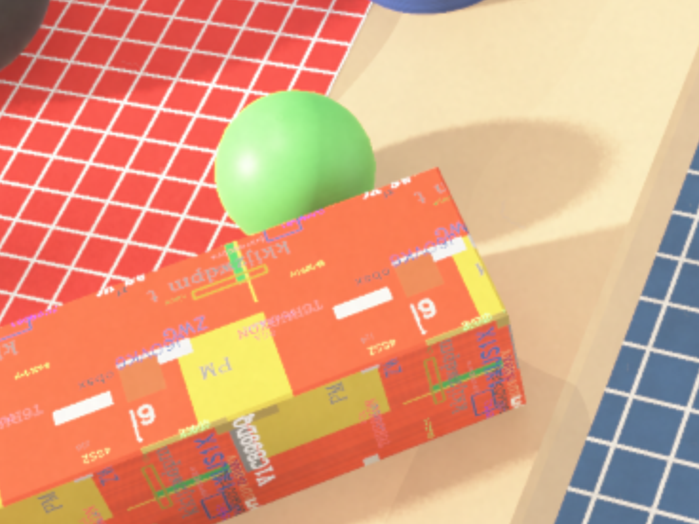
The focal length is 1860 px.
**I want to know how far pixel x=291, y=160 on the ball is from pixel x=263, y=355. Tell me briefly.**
About 56mm, straight-line.

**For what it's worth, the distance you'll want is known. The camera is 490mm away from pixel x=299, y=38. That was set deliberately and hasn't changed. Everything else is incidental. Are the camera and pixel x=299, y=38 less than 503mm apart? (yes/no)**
Yes

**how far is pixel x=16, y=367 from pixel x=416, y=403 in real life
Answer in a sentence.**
It comes to 84mm.

